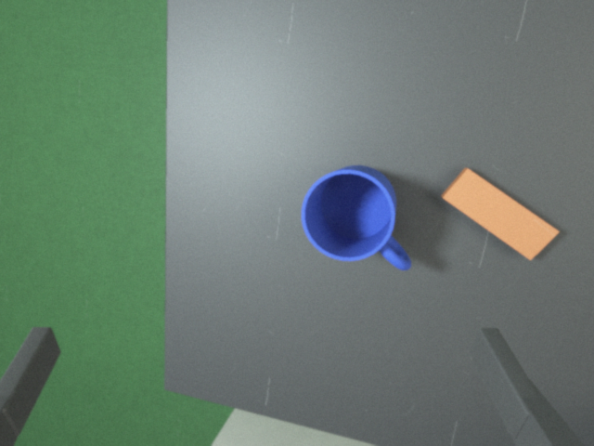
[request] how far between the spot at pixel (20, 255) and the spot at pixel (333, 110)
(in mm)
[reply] 1563 millimetres
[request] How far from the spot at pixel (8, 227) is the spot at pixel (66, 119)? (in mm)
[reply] 506 millimetres
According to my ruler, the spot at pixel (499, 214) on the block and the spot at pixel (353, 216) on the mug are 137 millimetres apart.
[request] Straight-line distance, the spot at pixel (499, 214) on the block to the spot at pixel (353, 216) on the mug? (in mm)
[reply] 137 millimetres
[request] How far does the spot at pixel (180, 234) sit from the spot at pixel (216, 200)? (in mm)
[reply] 68 millimetres
